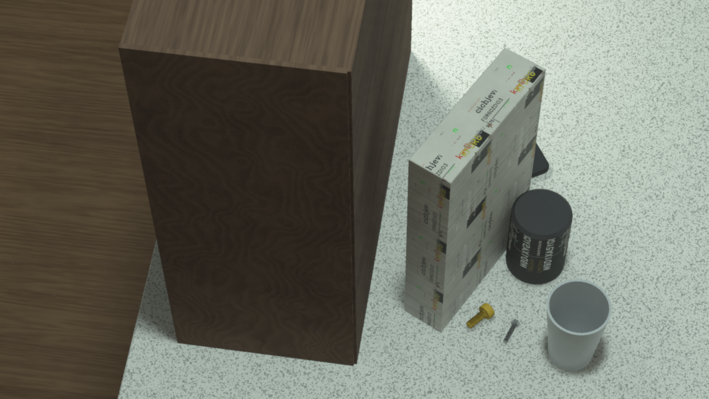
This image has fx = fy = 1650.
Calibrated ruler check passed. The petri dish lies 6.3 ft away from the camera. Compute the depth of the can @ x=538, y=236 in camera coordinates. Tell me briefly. It's roughly 6.4 ft from the lens.
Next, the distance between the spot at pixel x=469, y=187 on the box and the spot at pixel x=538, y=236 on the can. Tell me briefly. roughly 0.6 ft
